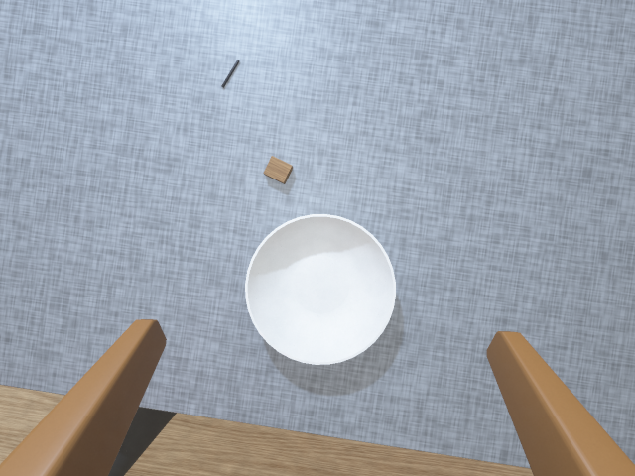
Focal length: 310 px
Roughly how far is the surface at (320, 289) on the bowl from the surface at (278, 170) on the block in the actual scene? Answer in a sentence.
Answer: I'd say 167 mm.
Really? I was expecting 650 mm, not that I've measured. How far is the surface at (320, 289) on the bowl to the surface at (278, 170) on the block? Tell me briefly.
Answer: roughly 167 mm
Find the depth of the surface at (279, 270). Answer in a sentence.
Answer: Its depth is about 411 mm.
